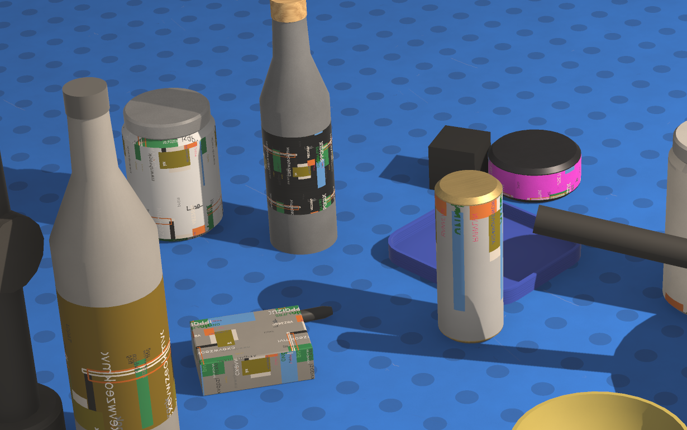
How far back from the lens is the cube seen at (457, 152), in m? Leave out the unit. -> 1.71
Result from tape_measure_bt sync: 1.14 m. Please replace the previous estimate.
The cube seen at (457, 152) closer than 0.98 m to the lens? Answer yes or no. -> No.
